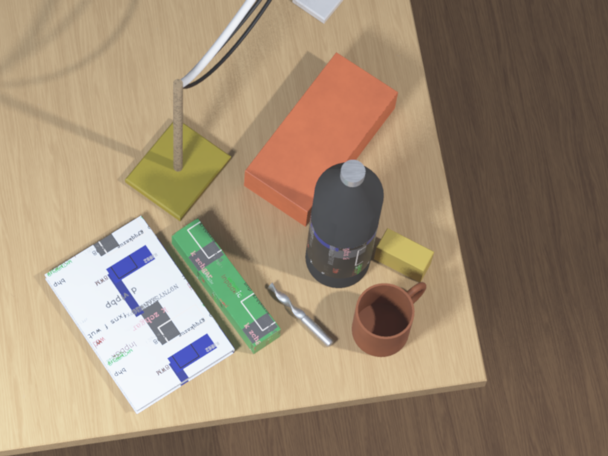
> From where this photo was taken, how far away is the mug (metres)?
3.26 m
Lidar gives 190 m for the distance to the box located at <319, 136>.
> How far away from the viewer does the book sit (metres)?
3.24 m
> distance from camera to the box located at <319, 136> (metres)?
Roughly 3.29 m. The 190 m figure must have the wrong number or unit.
